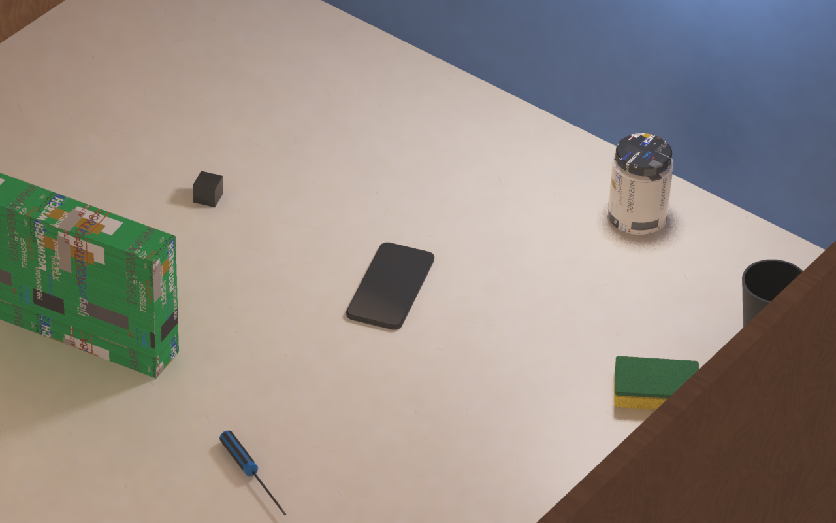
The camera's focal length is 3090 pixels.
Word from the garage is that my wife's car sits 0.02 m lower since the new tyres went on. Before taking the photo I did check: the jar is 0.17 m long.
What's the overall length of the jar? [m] 0.17
